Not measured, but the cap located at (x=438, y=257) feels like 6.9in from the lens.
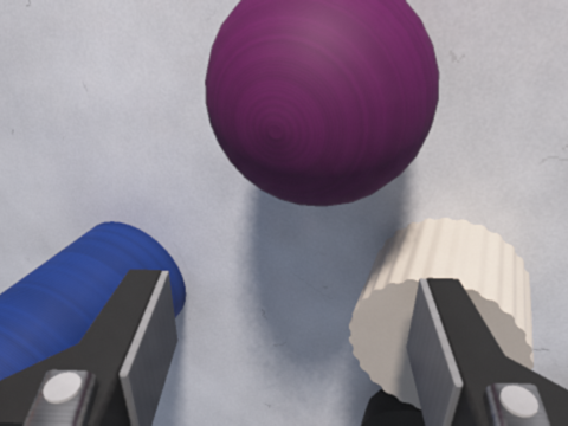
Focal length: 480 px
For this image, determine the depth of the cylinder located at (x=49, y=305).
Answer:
Around 5.1in
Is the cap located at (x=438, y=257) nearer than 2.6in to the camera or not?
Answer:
No
